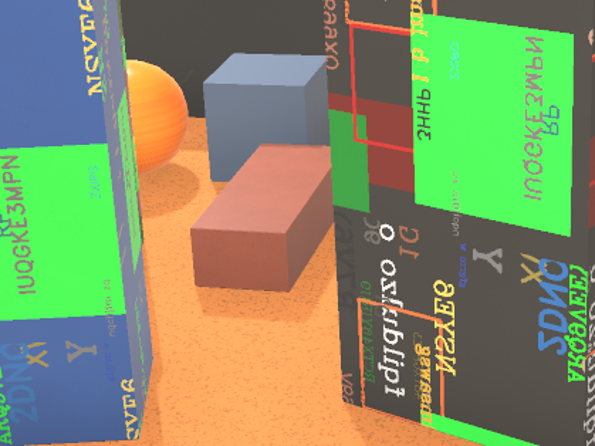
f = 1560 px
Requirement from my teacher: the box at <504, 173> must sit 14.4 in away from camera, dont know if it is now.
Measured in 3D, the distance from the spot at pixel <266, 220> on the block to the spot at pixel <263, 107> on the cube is 4.5 in.
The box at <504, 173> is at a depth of 19 in.
